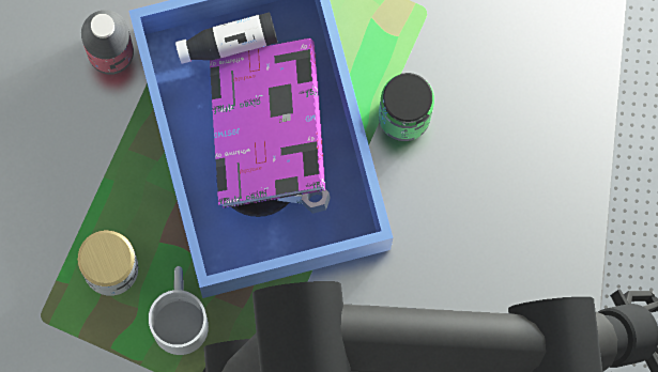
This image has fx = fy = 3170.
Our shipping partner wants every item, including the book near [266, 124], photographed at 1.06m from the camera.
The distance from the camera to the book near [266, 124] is 4.17m.
